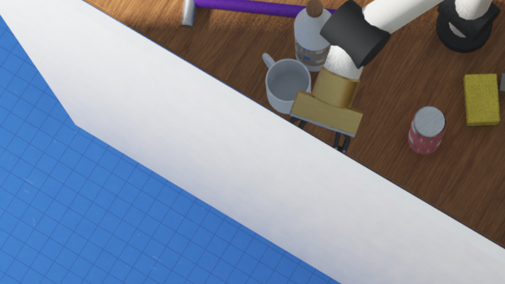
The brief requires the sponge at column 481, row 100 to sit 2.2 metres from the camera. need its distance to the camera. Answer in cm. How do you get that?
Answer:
Real size ≈ 10.1 cm
Edges: (479, 74), (483, 125)
Apparent size = sqrt((483 - 479)^2 + (125 - 74)^2) = 51 px
Focal length ≈ 1520 px
Distance = focal length * real size / apparent size = 1520 * 10.1 / 51 = 301.0 cm
